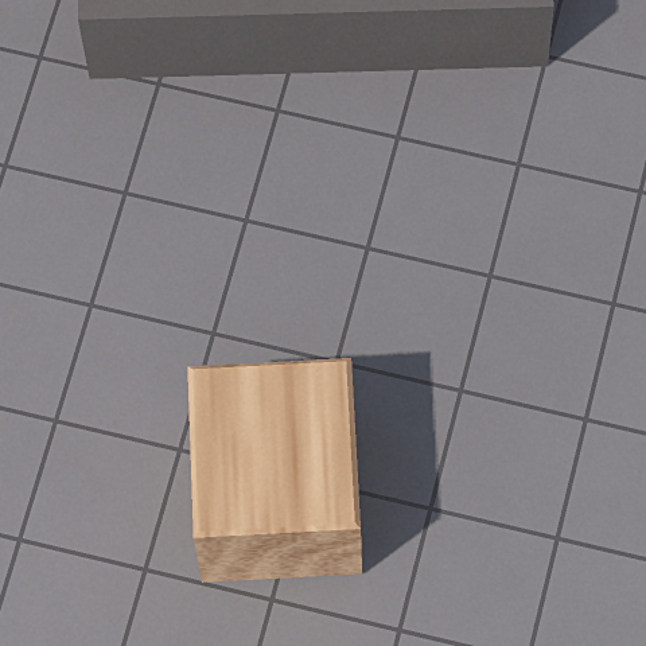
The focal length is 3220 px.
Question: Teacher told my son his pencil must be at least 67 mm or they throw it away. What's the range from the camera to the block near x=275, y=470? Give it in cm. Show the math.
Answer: Physical size ≈ 3.3 cm
Edges: (191, 474), (356, 465)
Apparent size = sqrt((356 - 191)^2 + (474 - 465)^2) = 165 px
Distance from the camera = focal length * physical size / apparent size = 3220 * 3.3 / 165 = 64.4 cm
